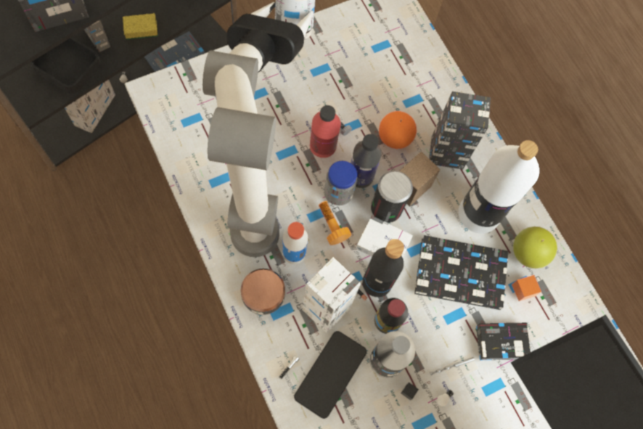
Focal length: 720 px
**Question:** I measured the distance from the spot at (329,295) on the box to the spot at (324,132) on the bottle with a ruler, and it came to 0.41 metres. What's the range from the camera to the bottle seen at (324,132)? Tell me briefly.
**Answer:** 1.605 metres from the camera.

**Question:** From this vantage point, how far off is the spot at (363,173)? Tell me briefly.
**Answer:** It's 1.62 metres away.

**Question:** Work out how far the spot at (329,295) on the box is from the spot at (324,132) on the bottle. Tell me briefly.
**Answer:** From what you told me, 0.41 metres.

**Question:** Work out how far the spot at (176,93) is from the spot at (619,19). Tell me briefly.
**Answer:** 1.014 metres

